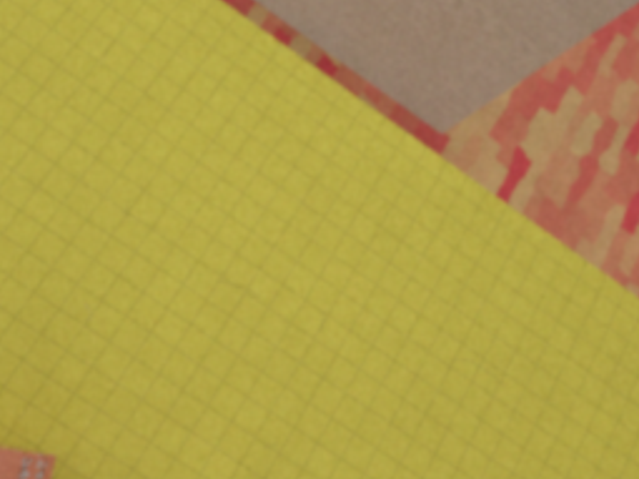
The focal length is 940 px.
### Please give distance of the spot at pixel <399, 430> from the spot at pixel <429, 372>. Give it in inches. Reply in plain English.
Approximately 0.8 inches.

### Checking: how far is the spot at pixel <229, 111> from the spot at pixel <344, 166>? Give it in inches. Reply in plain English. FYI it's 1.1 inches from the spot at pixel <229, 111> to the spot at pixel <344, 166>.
Using the given value, 1.1 inches.

